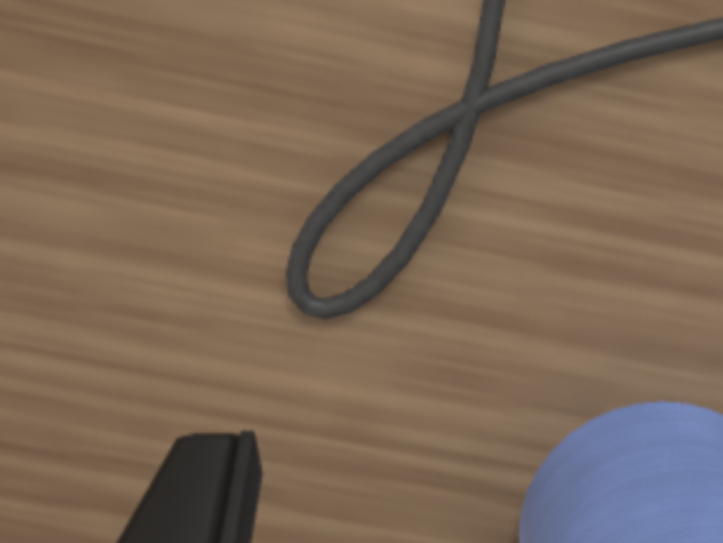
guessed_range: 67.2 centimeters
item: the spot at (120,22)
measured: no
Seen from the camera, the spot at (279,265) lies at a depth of 38 centimeters.
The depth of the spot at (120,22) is 36.5 centimeters.
